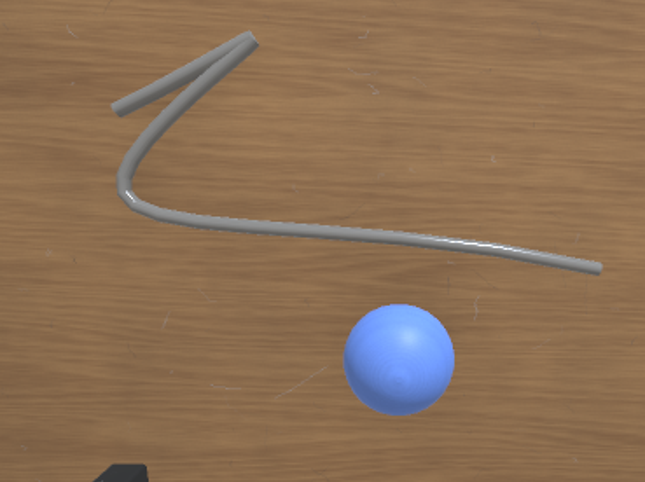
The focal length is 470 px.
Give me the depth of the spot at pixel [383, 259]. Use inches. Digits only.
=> 7.7
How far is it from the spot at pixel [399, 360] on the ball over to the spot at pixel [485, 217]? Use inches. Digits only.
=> 2.8
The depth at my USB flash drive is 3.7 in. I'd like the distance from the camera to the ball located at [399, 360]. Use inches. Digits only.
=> 6.1
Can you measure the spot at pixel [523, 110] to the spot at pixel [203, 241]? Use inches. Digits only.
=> 5.5
